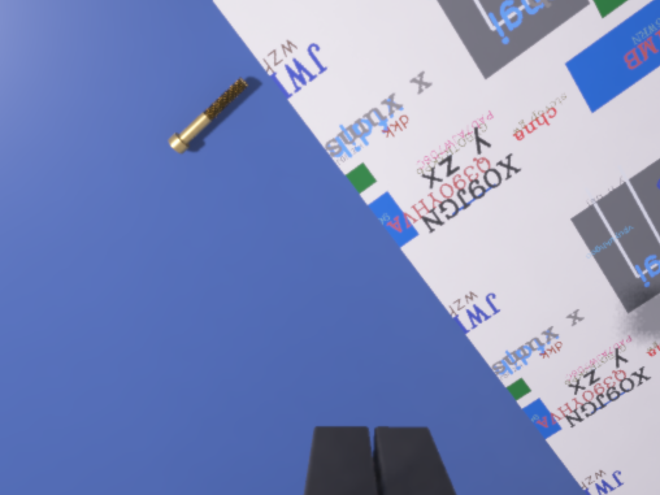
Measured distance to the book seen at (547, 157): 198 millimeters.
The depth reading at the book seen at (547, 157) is 198 millimeters.
